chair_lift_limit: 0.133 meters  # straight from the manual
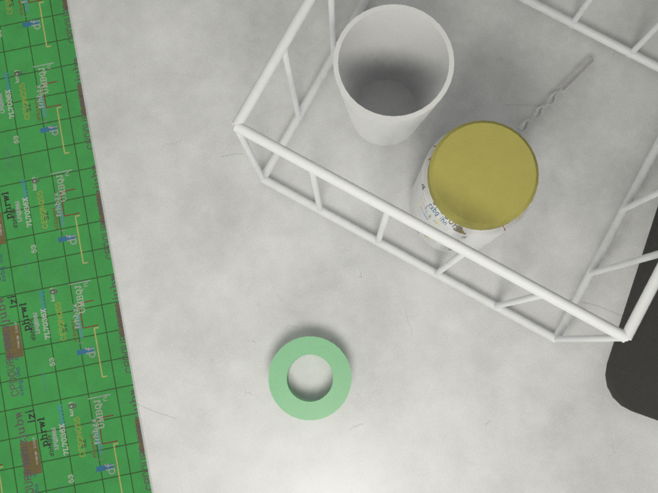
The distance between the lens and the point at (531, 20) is 0.612 meters.
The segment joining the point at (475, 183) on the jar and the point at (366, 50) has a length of 0.134 meters.
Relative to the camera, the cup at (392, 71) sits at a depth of 0.59 meters.
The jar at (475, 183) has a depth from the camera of 0.474 meters.
